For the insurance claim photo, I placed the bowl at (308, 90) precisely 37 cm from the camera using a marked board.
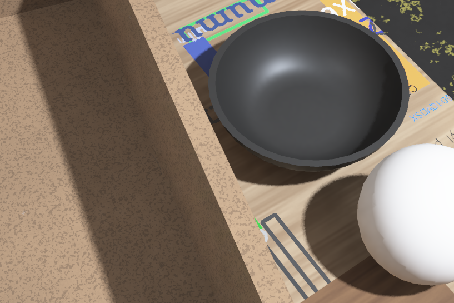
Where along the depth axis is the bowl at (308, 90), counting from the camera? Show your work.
Depth ≈ 37.0 cm (from the question)
There's nothing to calculate: the depth is 37.0 cm.
